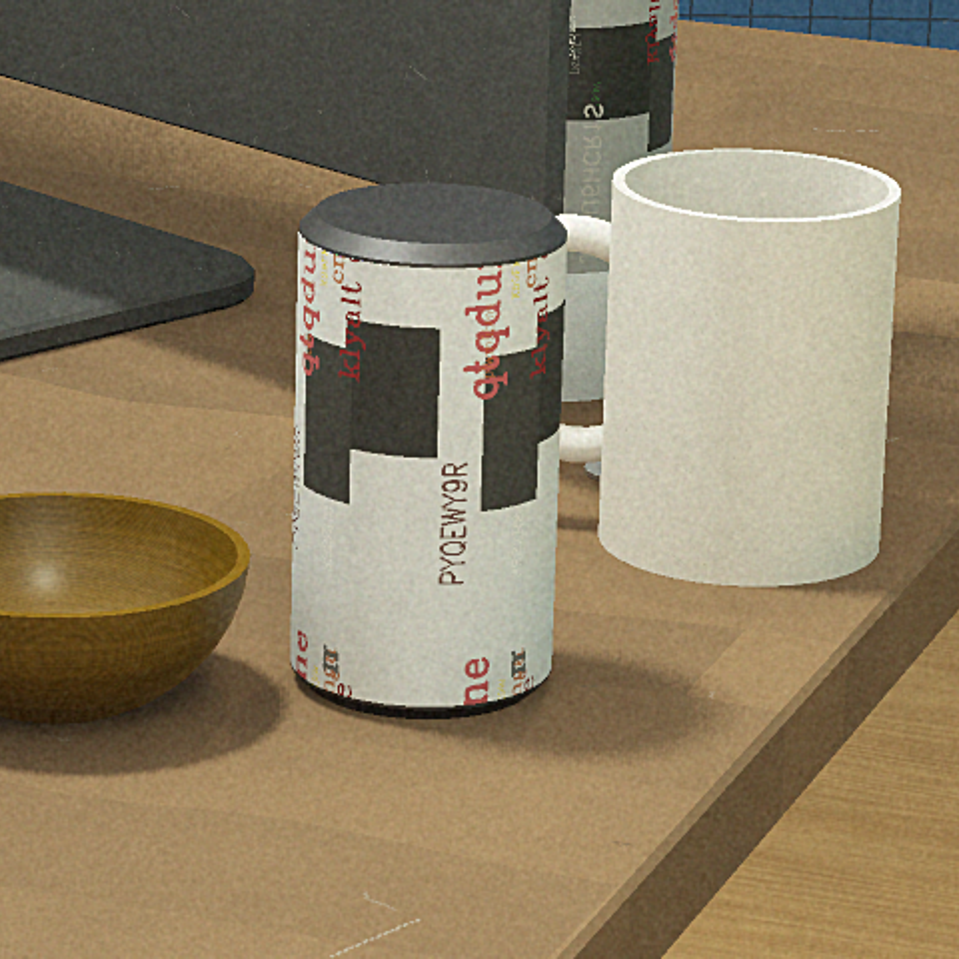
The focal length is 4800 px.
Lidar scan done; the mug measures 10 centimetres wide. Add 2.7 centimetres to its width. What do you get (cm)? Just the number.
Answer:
12.7
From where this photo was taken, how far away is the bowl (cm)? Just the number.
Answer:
161.5
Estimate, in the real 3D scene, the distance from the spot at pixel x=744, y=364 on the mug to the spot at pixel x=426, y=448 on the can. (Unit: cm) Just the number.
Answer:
18.3
